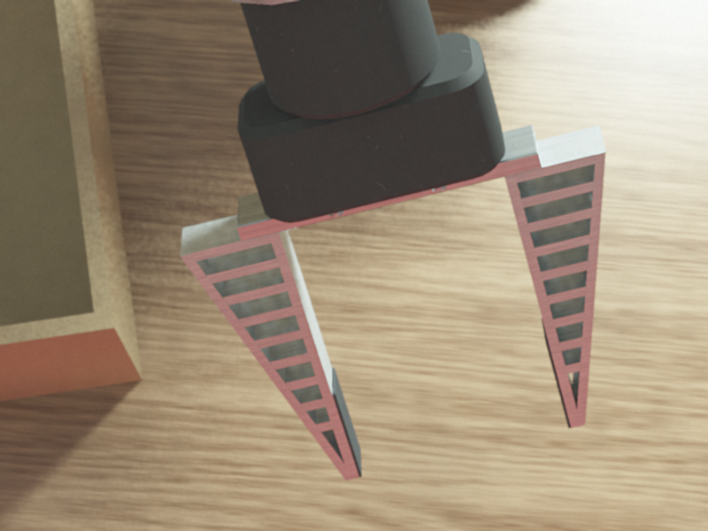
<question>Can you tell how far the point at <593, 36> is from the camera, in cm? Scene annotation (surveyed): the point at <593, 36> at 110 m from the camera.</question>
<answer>110 m can't be right. It looks like about 113.6 cm.</answer>
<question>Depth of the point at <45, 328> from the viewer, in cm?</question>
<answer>98.3 cm</answer>
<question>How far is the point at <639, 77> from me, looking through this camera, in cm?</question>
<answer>113.1 cm</answer>
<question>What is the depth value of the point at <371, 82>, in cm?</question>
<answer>71.5 cm</answer>
